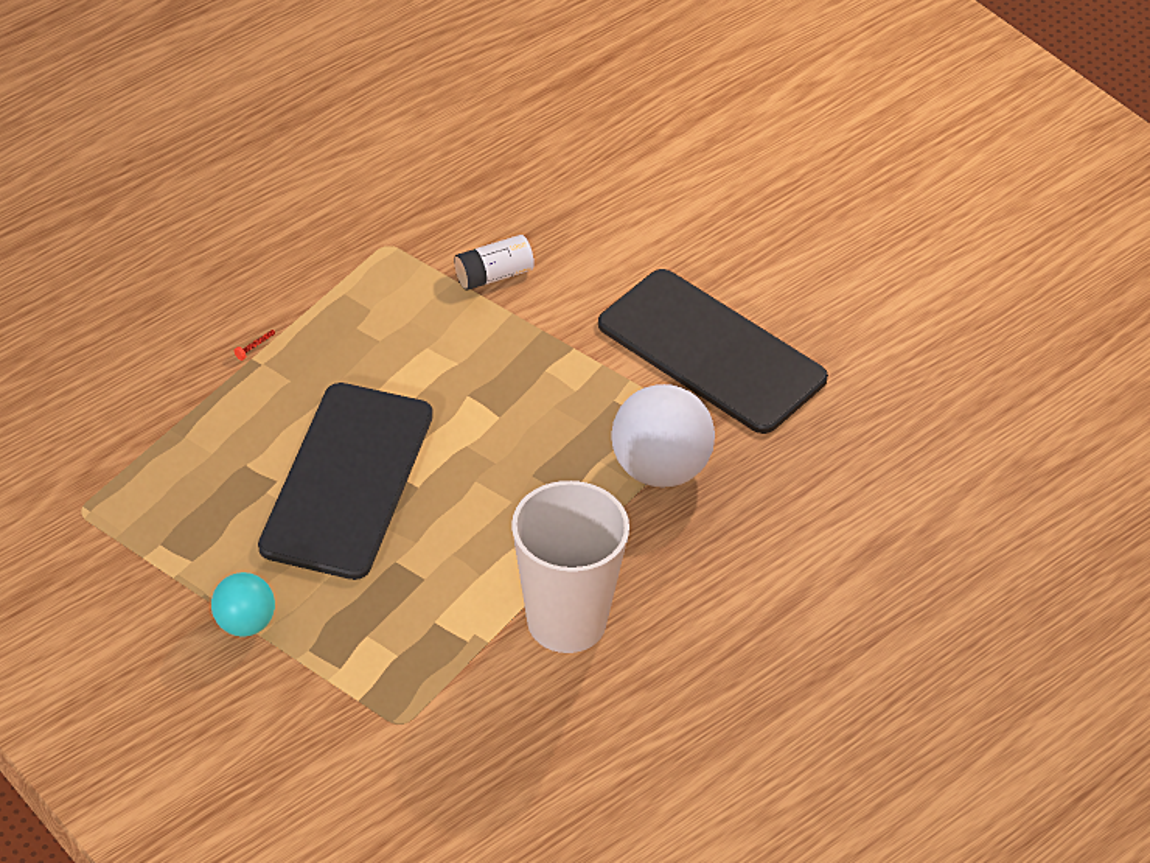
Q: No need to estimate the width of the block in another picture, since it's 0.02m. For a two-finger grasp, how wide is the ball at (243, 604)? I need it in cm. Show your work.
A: Distance from the camera ≈ 179.0 cm
Edges: (212, 604), (274, 604)
Size in the image = 274 − 212 = 62 px
Focal length ≈ 2890 px
Physical size = distance from the camera × size in the image / focal length = 179.0 × 62 / 2890 = 3.8 cm
